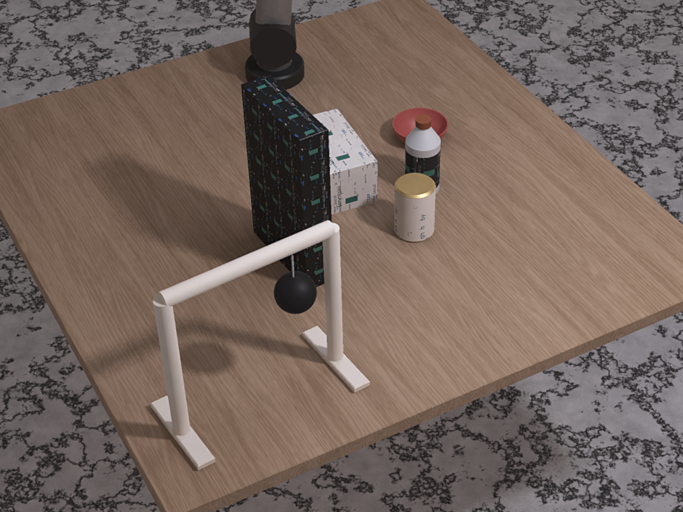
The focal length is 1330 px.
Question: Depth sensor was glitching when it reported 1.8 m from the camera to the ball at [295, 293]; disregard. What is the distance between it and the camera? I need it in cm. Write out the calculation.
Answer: True span ≈ 6.5 cm
Opposite edges: (276, 282), (314, 301)
Span in the image = √((314 - 276)² + (301 - 282)²) = 42 px
Distance from the camera = focal length · true span / span in the image = 1330 · 6.5 / 42 = 205.8 cm
